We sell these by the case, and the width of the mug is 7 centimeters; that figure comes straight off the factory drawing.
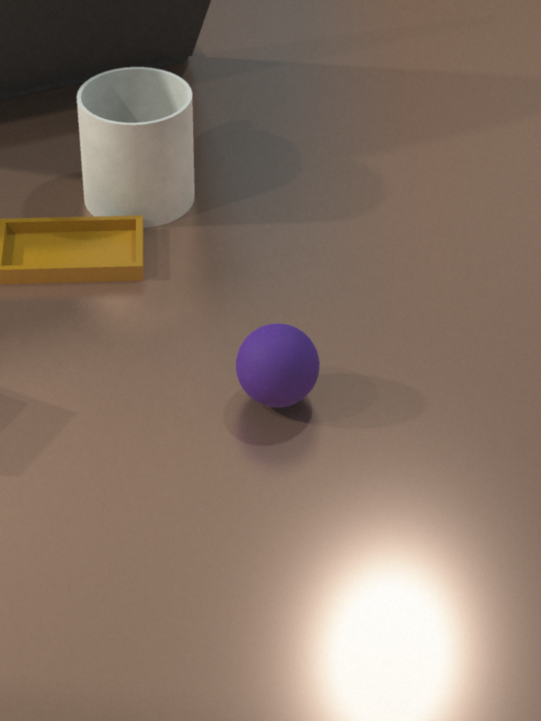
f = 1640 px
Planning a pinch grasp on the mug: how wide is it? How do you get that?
Actual size = 7.0 cm (as stated)
Answer: 7.0 cm
